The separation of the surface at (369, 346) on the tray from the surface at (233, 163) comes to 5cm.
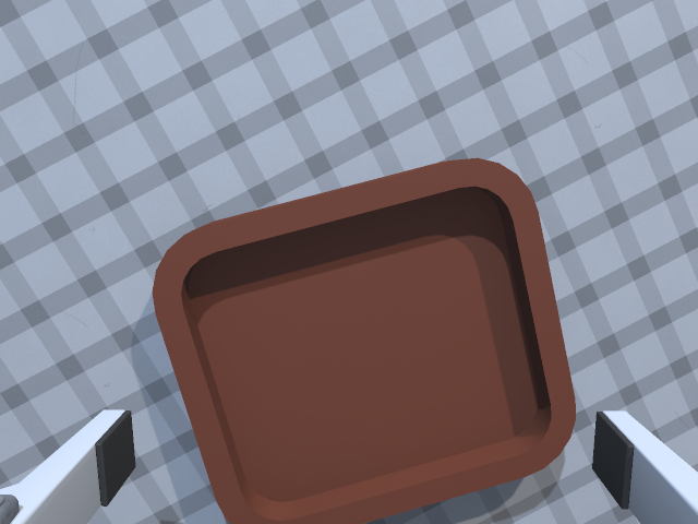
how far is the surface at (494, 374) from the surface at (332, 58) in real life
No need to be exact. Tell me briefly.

8cm

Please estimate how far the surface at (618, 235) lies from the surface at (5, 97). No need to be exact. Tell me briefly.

It comes to 14cm.

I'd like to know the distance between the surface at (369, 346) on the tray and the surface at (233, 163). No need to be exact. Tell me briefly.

Based on your figure, 5cm.

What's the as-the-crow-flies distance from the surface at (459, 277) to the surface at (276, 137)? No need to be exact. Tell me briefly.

5cm

